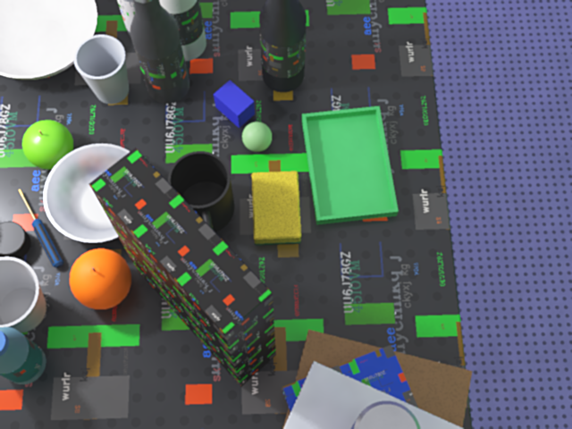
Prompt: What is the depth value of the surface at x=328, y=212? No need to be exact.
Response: 109 centimeters.

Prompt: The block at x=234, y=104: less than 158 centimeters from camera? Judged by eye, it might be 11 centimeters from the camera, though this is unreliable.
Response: Yep.

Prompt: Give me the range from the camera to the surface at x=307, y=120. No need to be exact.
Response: 113 centimeters.

